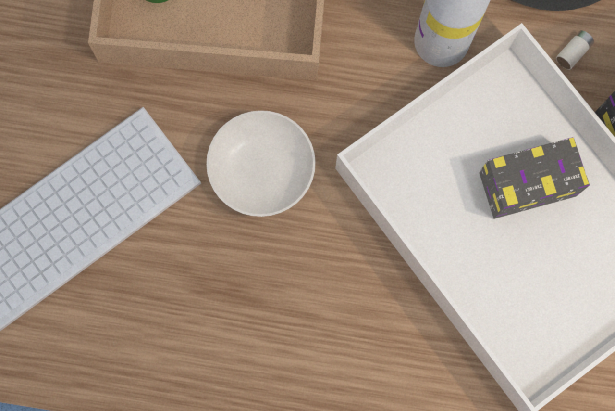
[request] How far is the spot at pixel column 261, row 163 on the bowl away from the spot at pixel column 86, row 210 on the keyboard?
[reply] approximately 0.24 meters
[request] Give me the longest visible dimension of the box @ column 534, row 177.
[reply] approximately 0.13 meters
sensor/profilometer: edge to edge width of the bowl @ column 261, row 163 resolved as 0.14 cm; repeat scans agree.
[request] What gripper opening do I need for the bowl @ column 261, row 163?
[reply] 0.14 cm can't be right. It looks like about 0.14 meters.
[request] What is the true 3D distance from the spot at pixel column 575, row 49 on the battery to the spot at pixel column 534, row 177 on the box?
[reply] approximately 0.21 meters
